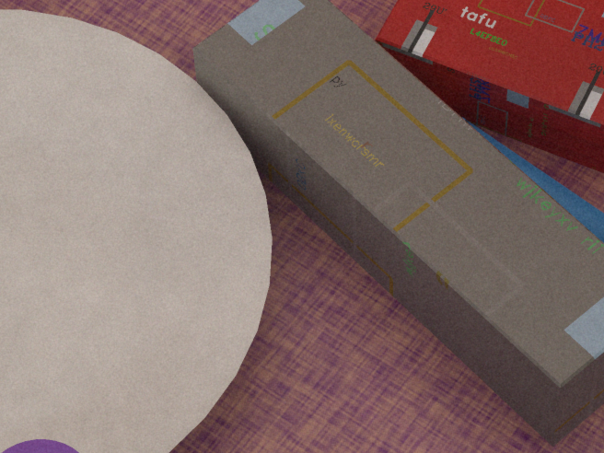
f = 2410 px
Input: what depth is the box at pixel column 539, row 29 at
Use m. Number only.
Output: 0.807
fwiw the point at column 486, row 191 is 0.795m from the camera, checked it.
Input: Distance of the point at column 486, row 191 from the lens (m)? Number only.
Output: 0.795
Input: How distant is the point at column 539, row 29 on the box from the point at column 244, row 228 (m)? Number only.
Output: 0.127
